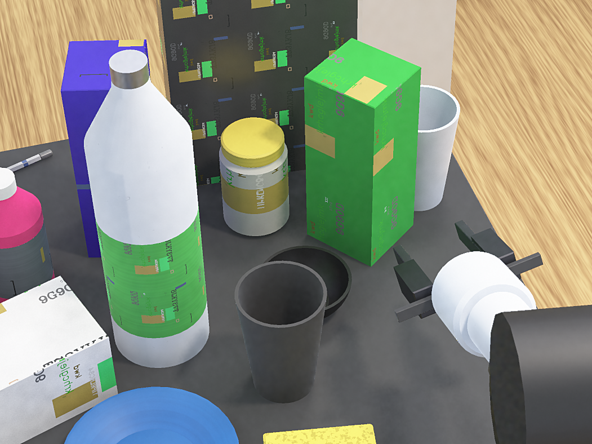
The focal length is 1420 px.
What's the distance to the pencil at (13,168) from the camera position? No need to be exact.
about 1.5 meters

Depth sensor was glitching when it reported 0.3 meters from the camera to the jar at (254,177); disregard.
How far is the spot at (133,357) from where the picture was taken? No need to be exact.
about 1.3 meters

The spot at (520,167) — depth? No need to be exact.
about 2.6 meters

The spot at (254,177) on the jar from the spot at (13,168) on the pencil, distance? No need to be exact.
about 0.3 meters

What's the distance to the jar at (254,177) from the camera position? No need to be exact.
about 1.3 meters

